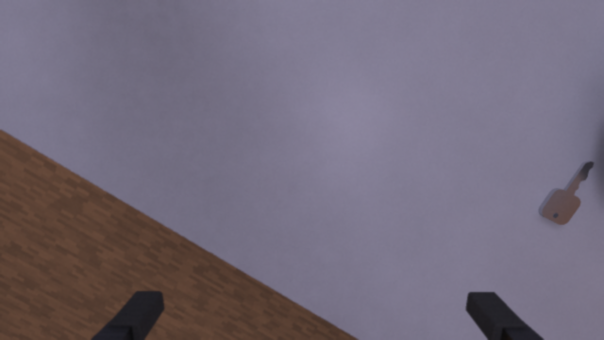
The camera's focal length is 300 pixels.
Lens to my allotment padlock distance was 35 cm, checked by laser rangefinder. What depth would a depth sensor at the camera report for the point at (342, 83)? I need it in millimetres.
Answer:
202
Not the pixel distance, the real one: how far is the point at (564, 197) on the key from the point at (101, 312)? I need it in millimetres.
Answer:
1452
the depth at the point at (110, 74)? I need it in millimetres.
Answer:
200
